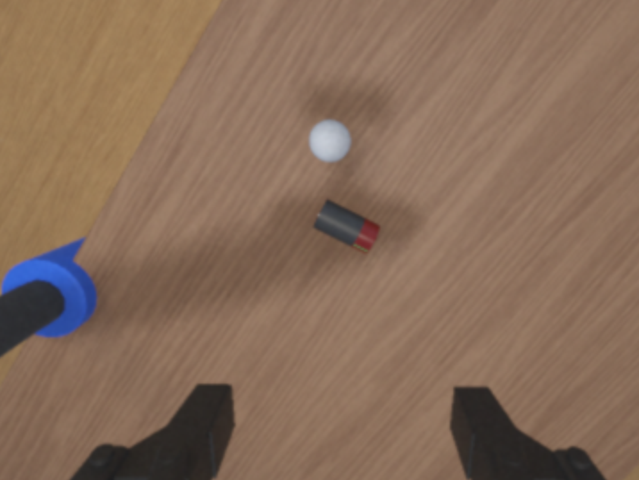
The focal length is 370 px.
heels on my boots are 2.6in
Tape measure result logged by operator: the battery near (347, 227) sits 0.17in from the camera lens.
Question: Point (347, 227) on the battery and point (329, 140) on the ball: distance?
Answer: 3.4in

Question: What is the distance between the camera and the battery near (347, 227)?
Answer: About 14.4in, going by the photo. Is 0.17in a typo?

